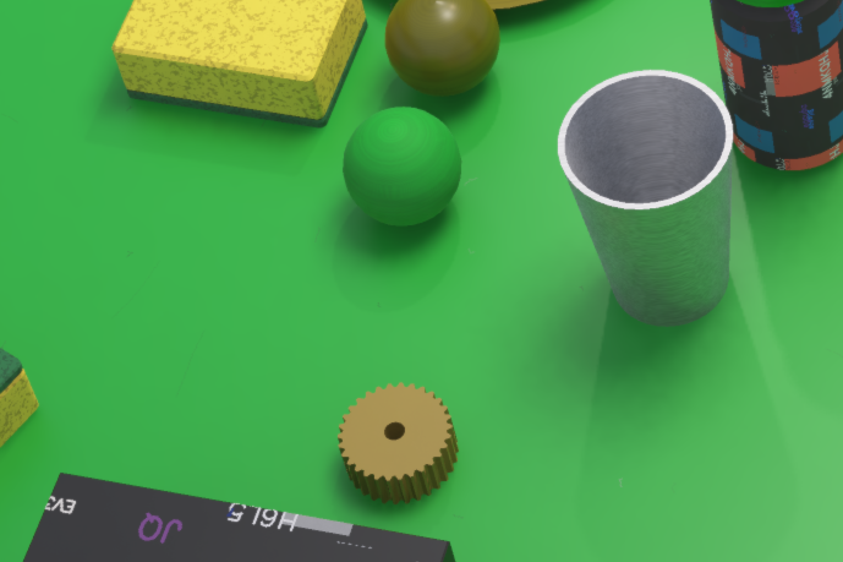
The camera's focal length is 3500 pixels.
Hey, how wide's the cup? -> roughly 0.2 ft
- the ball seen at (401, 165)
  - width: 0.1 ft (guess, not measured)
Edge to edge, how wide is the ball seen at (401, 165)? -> roughly 0.2 ft
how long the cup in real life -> roughly 0.4 ft
